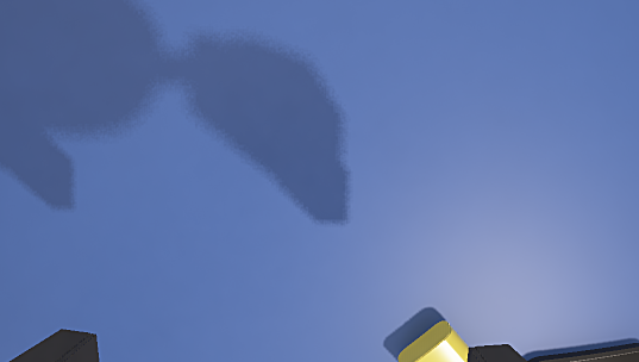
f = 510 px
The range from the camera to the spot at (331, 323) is 20.7 centimeters.
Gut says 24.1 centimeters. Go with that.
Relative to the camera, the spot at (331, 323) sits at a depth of 20.7 centimeters.
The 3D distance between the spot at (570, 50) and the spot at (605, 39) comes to 1.9 centimeters.
